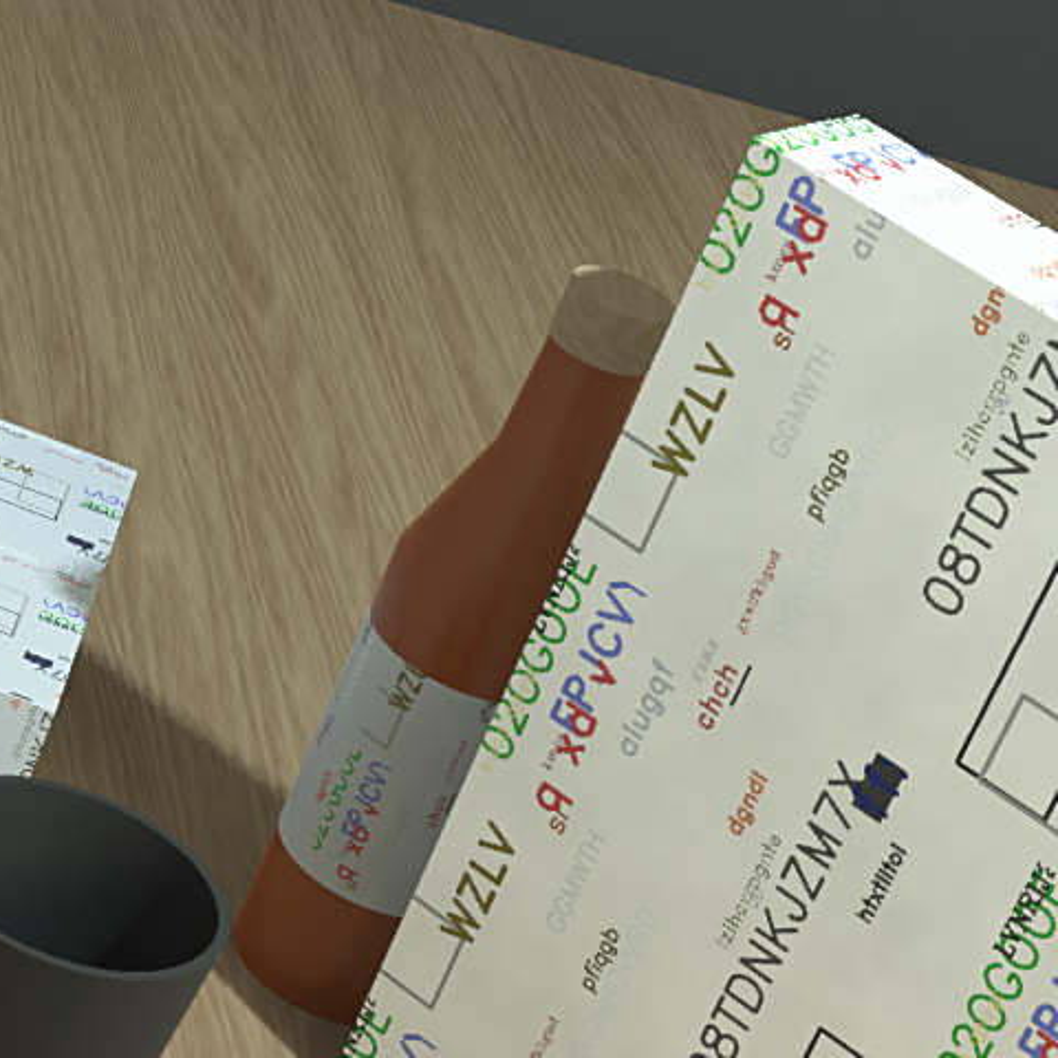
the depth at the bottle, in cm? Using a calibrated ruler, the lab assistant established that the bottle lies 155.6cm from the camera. 155.6cm
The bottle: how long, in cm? approx. 31.5cm
